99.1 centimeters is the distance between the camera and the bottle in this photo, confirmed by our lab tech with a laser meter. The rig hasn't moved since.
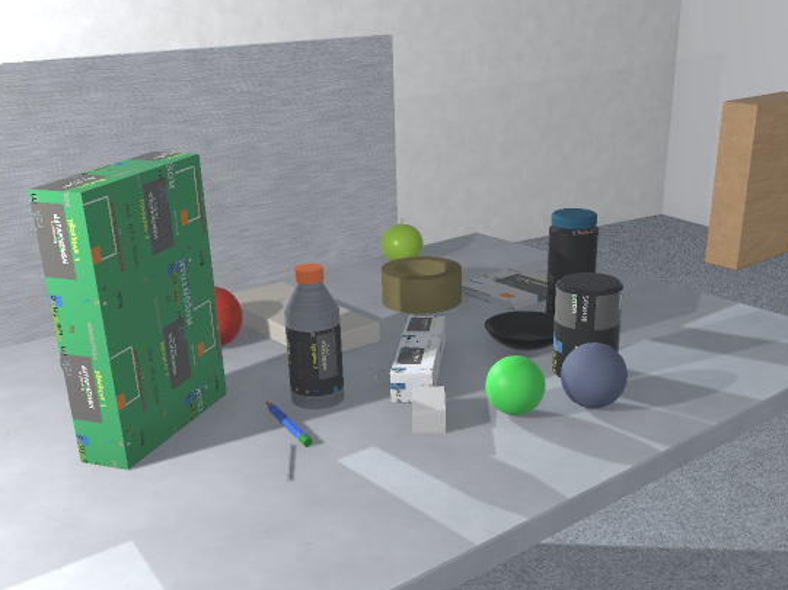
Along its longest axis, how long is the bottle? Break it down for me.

Distance ~ 99.1 cm, as given
Edge pixels: (307, 263), (319, 409)
Apparent size = sqrt((319 - 307)**2 + (409 - 263)**2) = 146 px
Focal length ~ 940 px
True size = distance * apparent size / focal length = 99.1 * 146 / 940 = 15.4 cm
